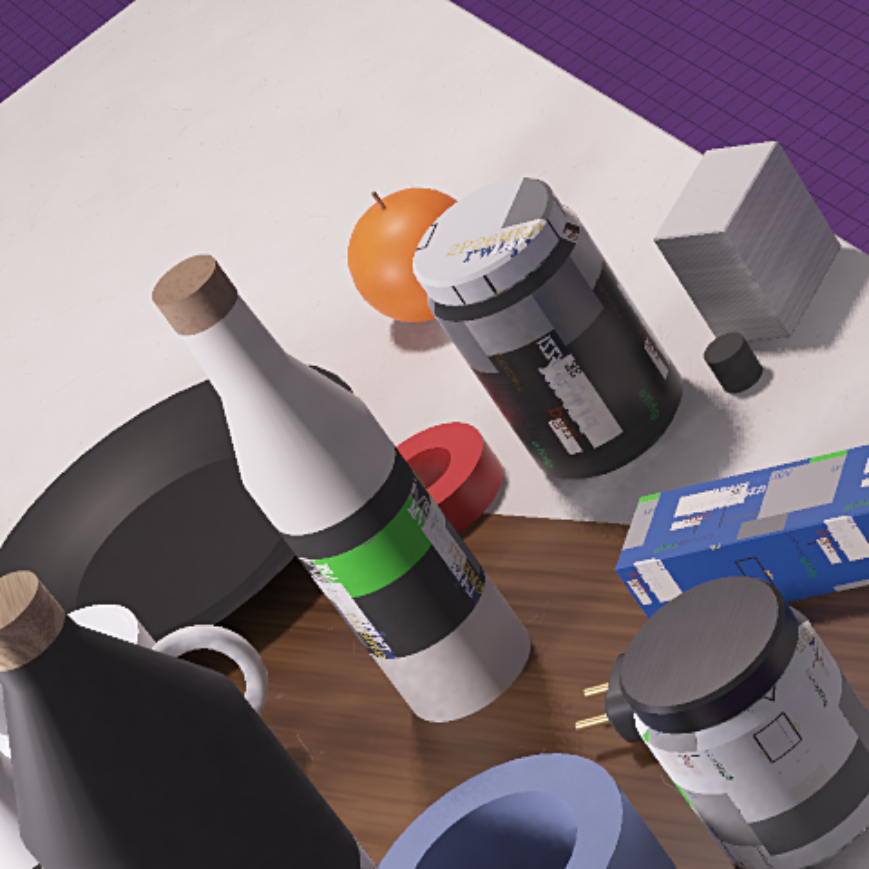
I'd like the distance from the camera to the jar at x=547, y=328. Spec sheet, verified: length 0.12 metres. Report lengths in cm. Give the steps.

True size = 12.0 cm, as given
Opposite edges: (461, 199), (634, 458)
Apparent size = sqrt((634 - 461)**2 + (458 - 199)**2) = 311 px
Focal length ~ 3910 px
Depth = focal length * true size / apparent size = 3910 * 12.0 / 311 = 150.9 cm
